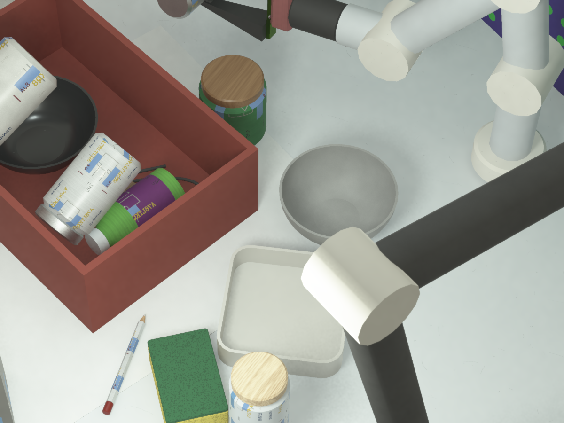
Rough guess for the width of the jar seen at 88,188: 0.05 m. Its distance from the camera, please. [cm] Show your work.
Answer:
Real size ≈ 6.7 cm
Edge pixels: (65, 170), (110, 207)
Apparent size = √((110 − 65)² + (207 − 170)²) = 58 px
Focal length ≈ 1500 px
Depth = focal length × real size / apparent size = 1500 × 6.7 / 58 = 173.3 cm
